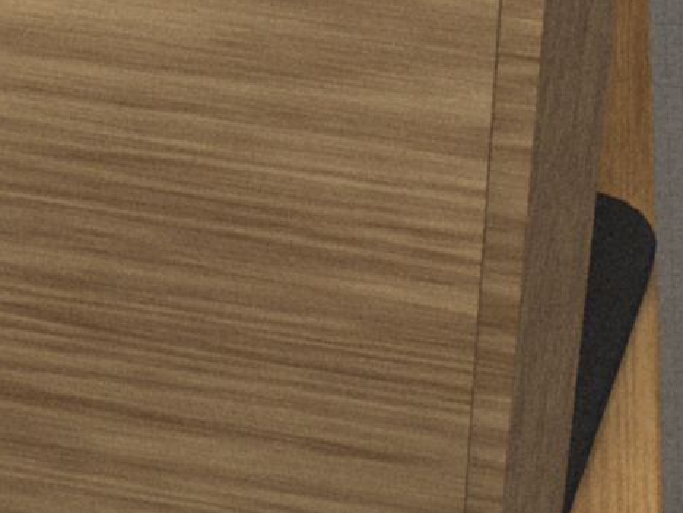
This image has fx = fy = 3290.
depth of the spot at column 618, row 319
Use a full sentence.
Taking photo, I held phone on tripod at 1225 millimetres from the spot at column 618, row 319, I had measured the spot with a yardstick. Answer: The spot at column 618, row 319 is at a depth of 1225 millimetres.
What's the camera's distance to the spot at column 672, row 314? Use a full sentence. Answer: The camera is separated from the spot at column 672, row 314 by 2238 millimetres.
